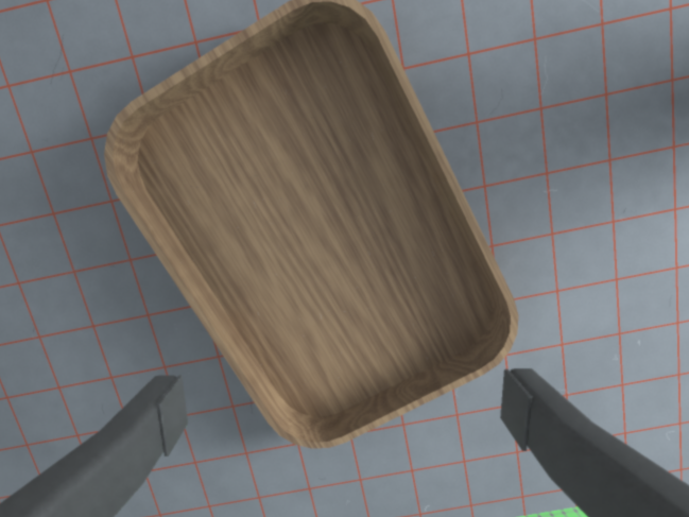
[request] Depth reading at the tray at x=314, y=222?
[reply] roughly 8 in
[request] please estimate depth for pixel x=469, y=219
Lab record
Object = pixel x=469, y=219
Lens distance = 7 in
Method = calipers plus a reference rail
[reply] 7 in
